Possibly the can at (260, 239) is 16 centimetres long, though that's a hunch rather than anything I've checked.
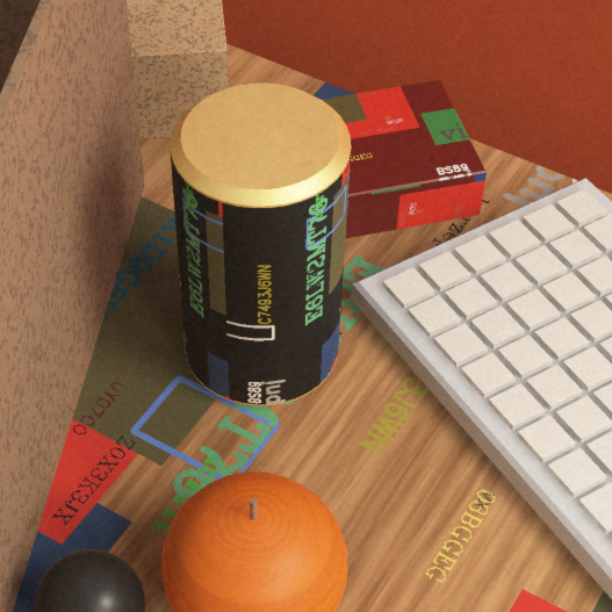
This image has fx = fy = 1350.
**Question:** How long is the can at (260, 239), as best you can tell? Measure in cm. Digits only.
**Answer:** 13.1

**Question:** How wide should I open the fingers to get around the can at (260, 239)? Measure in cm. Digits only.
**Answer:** 6.3

